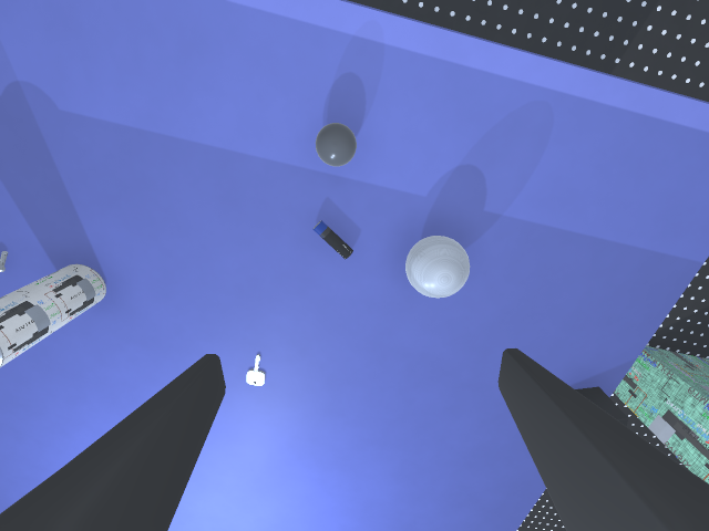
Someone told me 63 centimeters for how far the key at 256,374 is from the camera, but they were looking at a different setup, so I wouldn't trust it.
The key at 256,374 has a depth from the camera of 45 centimeters.
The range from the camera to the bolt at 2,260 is 38 centimeters.
